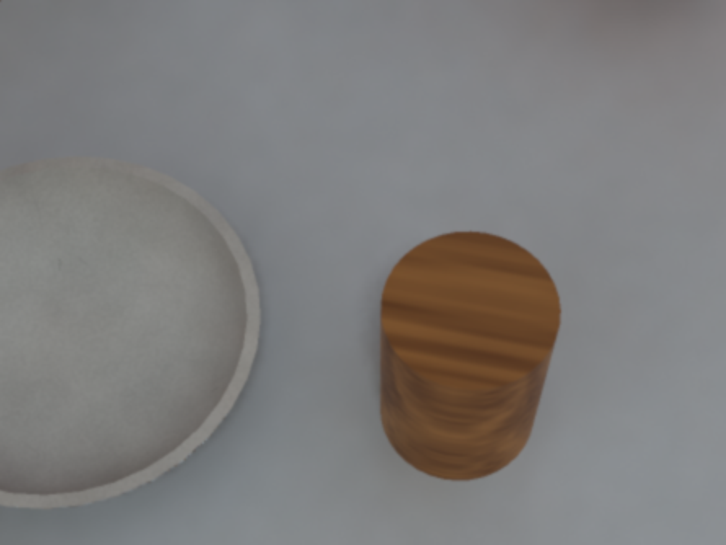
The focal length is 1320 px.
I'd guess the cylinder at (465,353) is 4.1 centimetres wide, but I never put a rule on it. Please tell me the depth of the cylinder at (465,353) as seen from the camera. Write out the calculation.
True size ≈ 3.5 cm
Edges: (380, 356), (550, 356)
Size in pixels = 550 - 380 = 170 px
Depth = focal length × true size / size in pixels = 1320 × 3.5 / 170 = 27.2 cm
